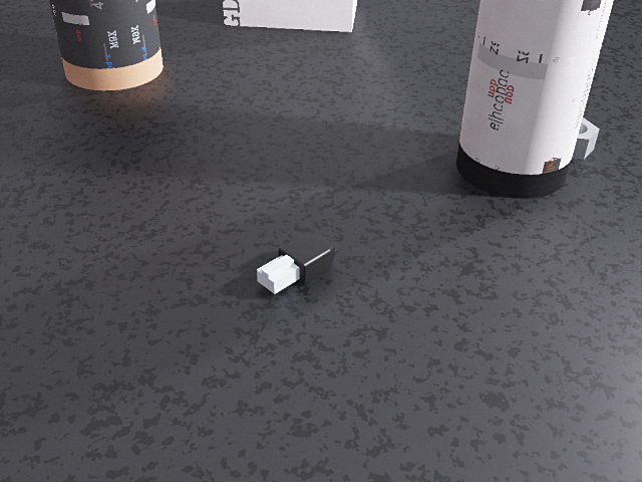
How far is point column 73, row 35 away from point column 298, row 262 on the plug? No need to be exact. 24cm
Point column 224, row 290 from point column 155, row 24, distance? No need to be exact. 23cm
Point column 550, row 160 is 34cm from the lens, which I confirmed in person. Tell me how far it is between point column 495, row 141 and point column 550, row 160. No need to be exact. 3cm
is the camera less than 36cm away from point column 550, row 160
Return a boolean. True
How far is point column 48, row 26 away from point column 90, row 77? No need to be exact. 11cm
